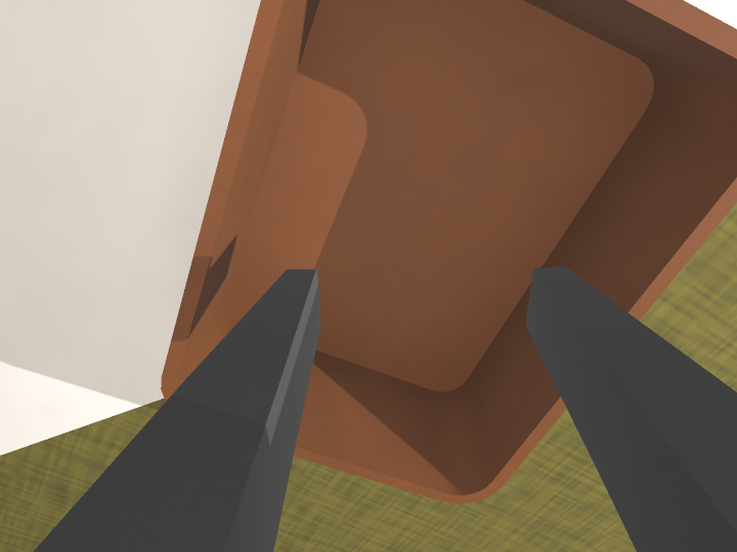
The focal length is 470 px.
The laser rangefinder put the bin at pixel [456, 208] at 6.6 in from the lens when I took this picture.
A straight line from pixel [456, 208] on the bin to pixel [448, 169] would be 0.6 in long.
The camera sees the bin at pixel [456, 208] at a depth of 6.6 in.
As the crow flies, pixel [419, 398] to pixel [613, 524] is 5.8 in.
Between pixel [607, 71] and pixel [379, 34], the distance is 2.8 in.
